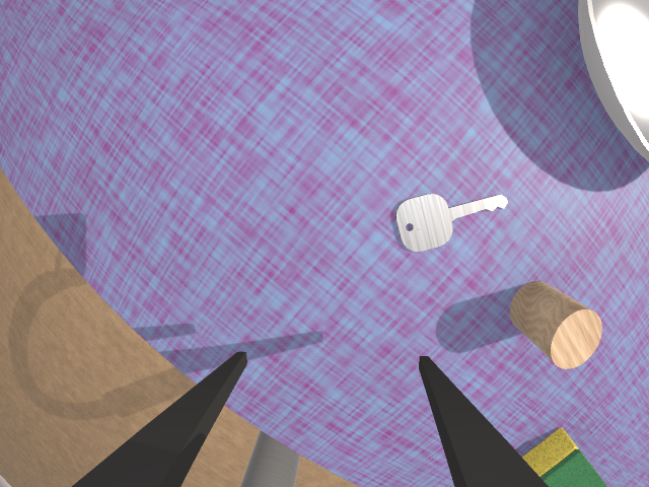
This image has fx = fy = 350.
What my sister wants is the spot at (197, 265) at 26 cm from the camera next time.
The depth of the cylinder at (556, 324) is 12.9 cm.
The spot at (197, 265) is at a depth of 18.7 cm.
